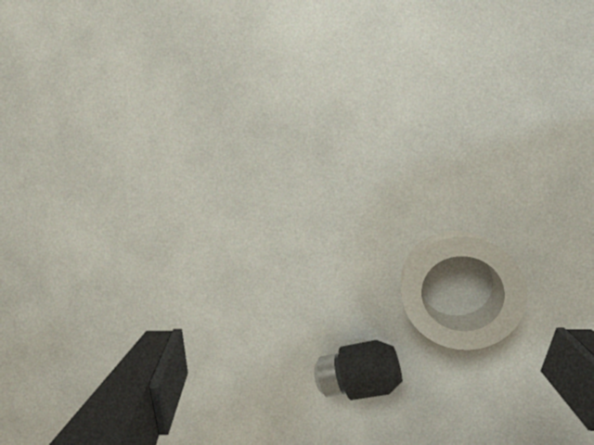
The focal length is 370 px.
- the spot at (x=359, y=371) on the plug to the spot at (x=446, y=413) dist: 2.1 inches
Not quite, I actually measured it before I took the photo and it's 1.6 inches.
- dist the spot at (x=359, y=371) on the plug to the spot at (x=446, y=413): 1.6 inches
